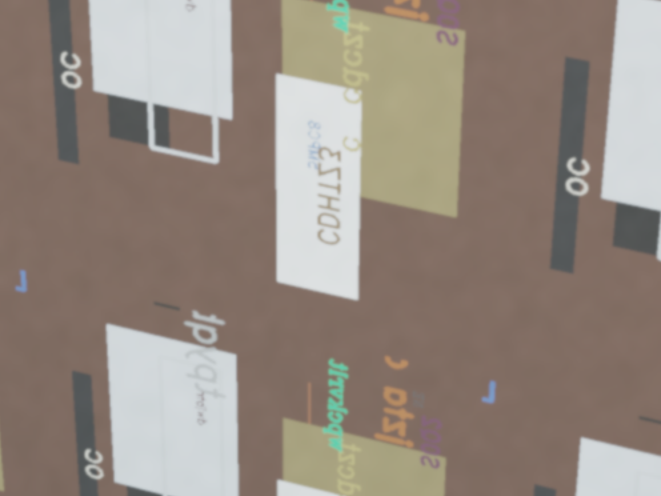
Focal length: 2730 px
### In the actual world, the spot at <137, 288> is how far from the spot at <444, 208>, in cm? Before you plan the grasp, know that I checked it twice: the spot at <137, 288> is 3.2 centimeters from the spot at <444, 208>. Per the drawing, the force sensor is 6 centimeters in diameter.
3.2 cm

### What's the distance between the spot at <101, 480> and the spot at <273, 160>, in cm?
~4.5 cm

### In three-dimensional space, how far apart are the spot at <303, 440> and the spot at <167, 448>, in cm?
~1.4 cm

